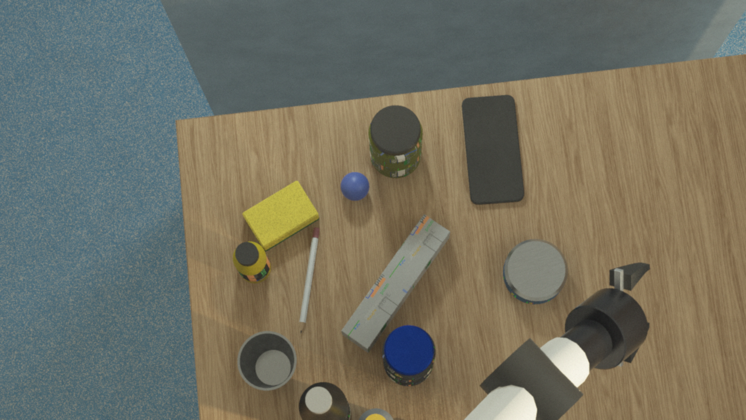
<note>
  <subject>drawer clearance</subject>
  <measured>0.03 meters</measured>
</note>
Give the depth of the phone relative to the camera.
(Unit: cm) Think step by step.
Real size ≈ 15.4 cm
Endpoints: (487, 96), (498, 203)
Size in pixels = √((498 - 487)² + (203 - 96)²) = 108 px
Focal length ≈ 1250 px
Depth = focal length · real size / size in pixels = 1250 · 15.4 / 108 = 178.2 cm
